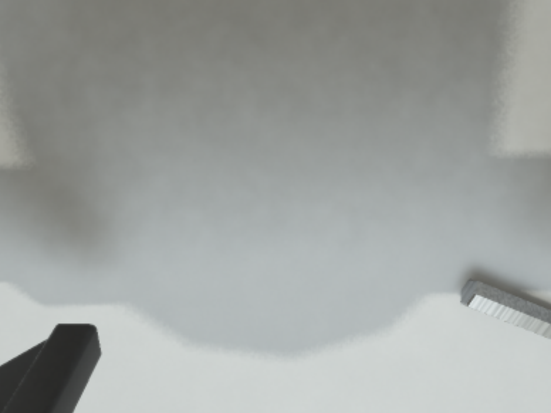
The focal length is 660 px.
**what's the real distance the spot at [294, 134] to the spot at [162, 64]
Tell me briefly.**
Estimated: 27 mm.

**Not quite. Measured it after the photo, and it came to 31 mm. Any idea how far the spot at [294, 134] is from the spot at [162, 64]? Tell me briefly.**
31 mm

